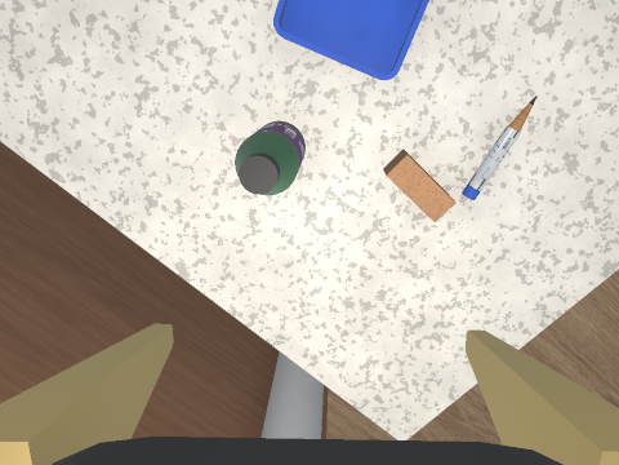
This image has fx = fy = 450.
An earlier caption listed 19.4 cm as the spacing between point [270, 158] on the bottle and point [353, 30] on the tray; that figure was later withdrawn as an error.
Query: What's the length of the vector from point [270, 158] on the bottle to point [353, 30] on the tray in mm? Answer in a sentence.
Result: Measured point to point, point [270, 158] on the bottle and point [353, 30] on the tray are 173 millimetres apart.
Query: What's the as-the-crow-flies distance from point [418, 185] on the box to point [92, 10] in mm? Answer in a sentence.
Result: In the real scene, point [418, 185] on the box and point [92, 10] are separated by 355 millimetres, point to point.
